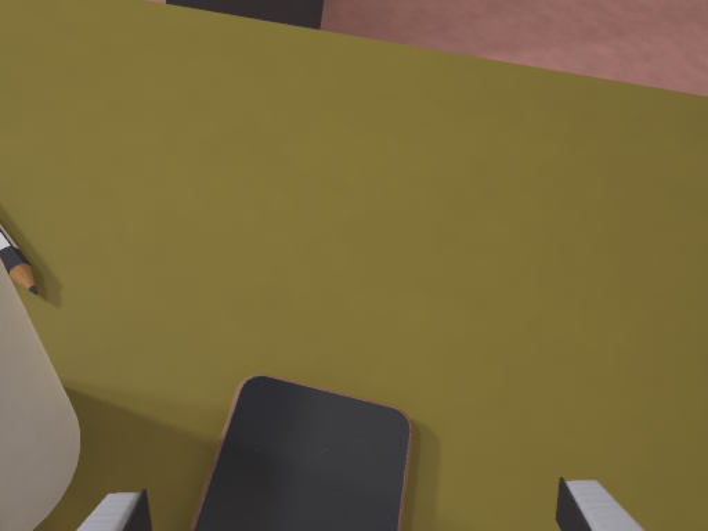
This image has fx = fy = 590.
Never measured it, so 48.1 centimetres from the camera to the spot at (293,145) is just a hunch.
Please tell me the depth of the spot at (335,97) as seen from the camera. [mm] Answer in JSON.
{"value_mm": 380}
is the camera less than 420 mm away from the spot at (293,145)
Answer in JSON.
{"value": true}
